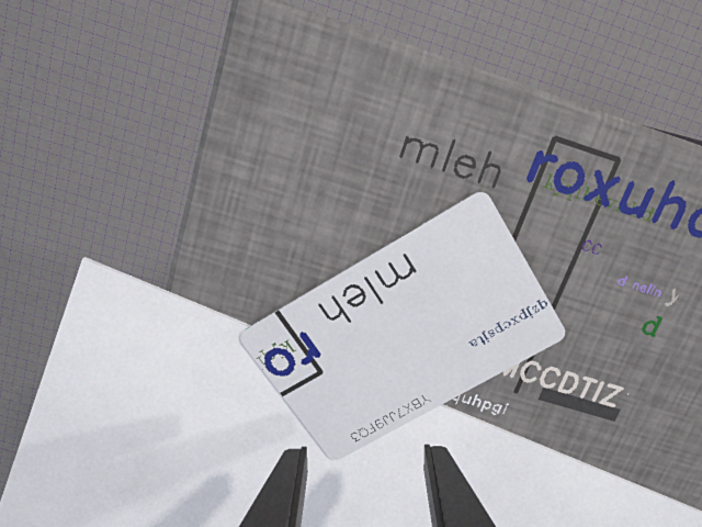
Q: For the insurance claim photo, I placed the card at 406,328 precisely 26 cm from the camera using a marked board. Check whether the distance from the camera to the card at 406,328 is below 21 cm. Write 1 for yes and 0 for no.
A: 0
